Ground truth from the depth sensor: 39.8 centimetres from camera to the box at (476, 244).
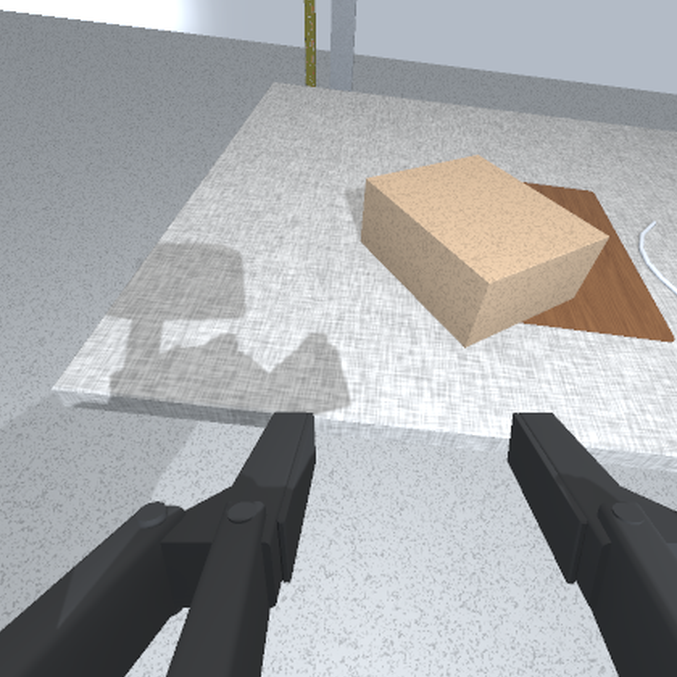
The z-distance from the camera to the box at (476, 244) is 39.8 centimetres.
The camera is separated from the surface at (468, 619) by 97.7 centimetres.
